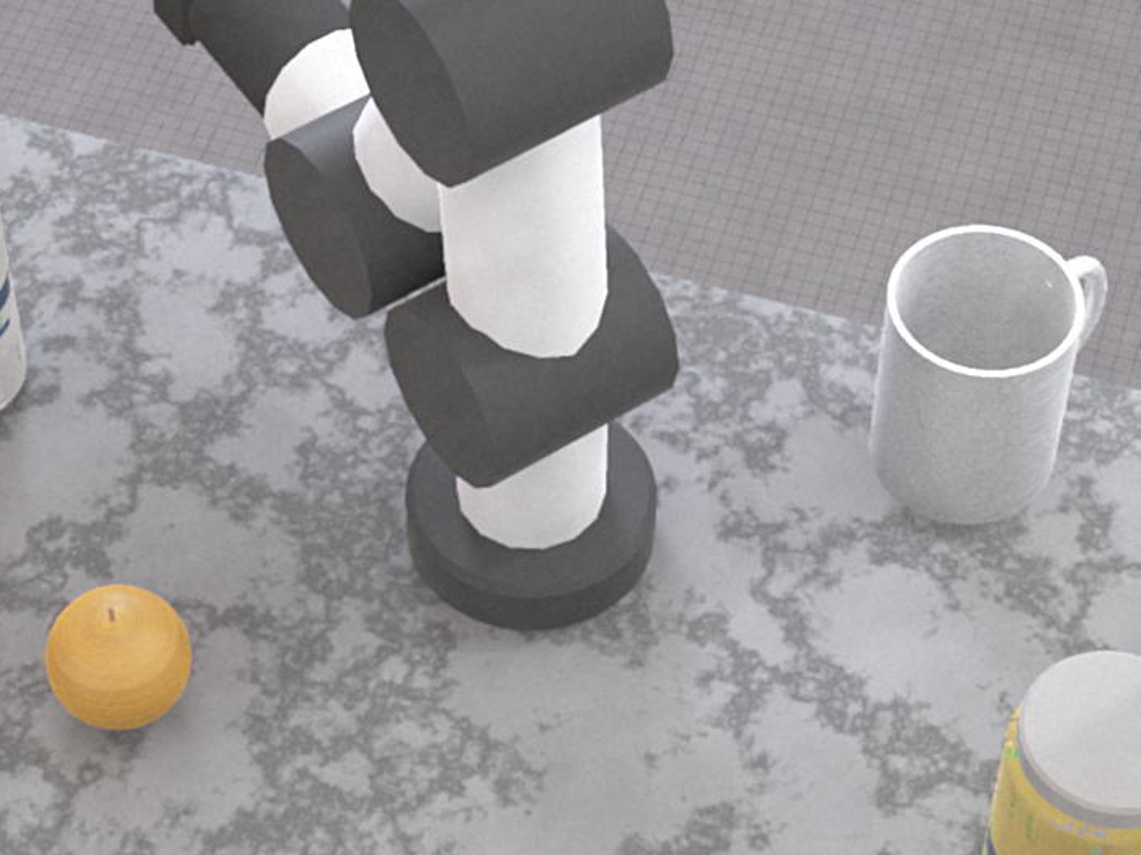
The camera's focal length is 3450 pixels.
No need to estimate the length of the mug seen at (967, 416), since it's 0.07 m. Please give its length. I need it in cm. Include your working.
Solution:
Actual size ≈ 7.0 cm (from the question)
So the length is 7.0 cm.
